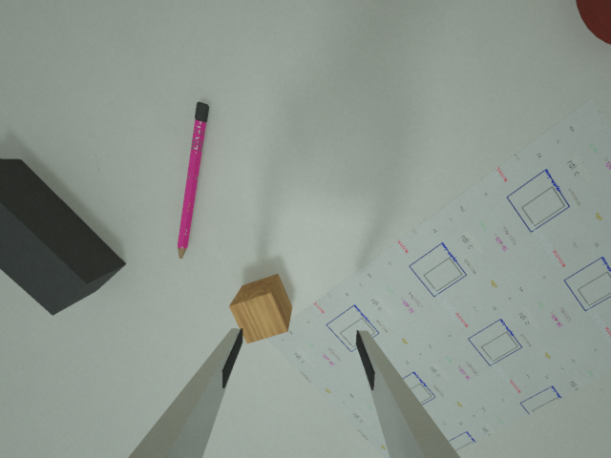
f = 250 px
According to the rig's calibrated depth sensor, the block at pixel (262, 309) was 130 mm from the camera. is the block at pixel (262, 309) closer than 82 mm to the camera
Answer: no
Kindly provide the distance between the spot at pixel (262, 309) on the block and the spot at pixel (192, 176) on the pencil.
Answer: 80 mm
